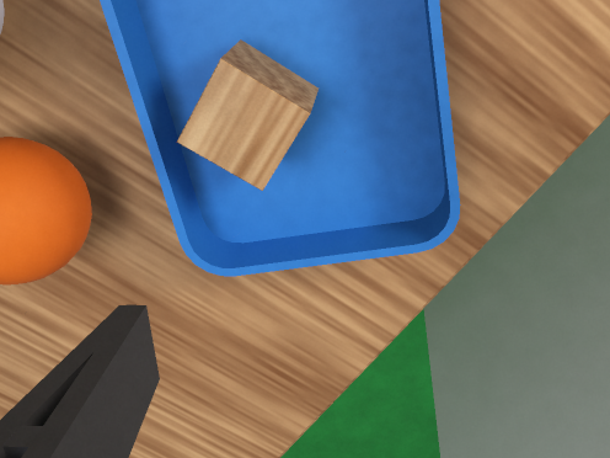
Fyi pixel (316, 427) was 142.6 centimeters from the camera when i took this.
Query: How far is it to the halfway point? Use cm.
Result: 71.3 centimeters.
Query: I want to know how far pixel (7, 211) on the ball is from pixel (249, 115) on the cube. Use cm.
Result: 9 centimeters.
